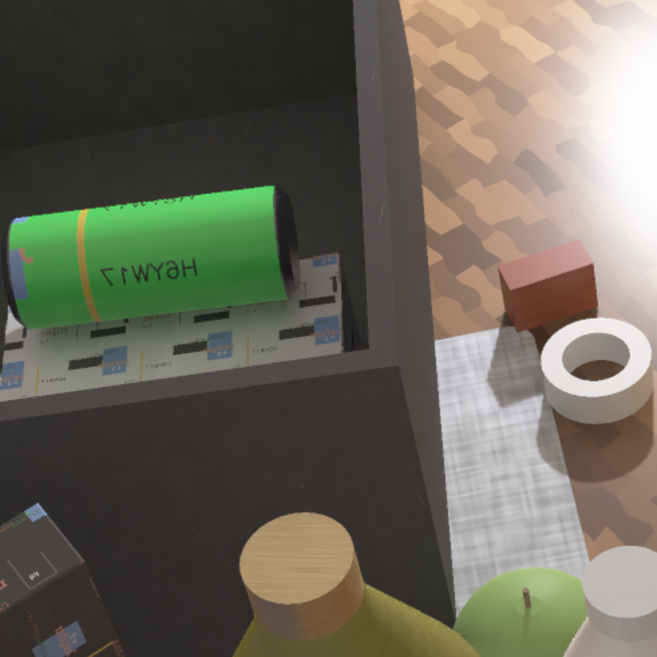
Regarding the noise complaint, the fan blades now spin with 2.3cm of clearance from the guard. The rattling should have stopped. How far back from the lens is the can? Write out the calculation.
Physical size ≈ 5.2 cm
Endpoints: (143, 202), (156, 313)
Size in the image = √((156 - 143)² + (313 - 202)²) = 112 px
Focal length ≈ 1980 px
Depth = focal length × physical size / size in the image = 1980 × 5.2 / 112 = 91.9 cm
